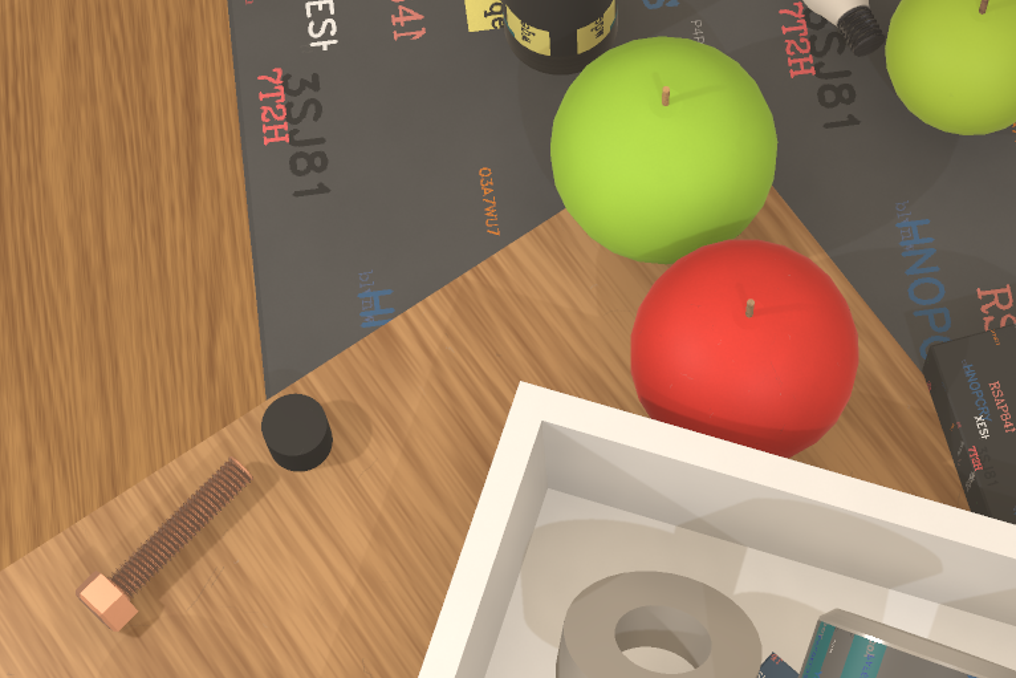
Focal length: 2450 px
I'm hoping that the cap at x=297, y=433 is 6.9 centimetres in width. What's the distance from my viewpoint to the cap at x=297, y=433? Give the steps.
True size ≈ 2.3 cm
Edges: (266, 442), (328, 422)
Size in the image = √((328 - 266)² + (442 - 422)²) = 65 px
Depth = focal length · true size / size in the image = 2450 · 2.3 / 65 = 86.7 cm
